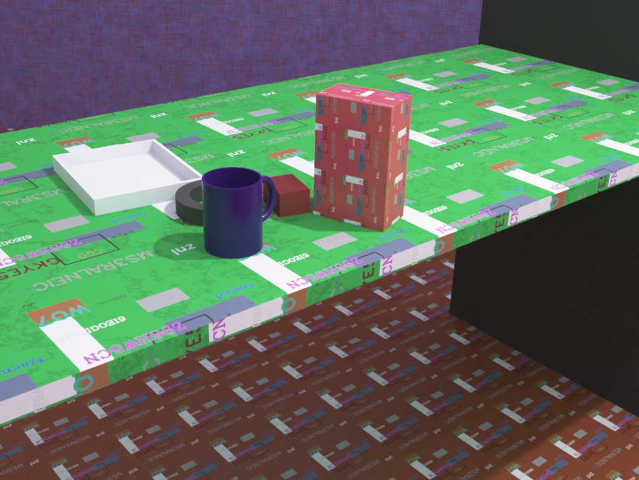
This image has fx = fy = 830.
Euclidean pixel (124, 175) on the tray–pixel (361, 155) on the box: 386 mm
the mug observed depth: 980 mm
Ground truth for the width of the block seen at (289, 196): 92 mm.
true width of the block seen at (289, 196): 92 mm
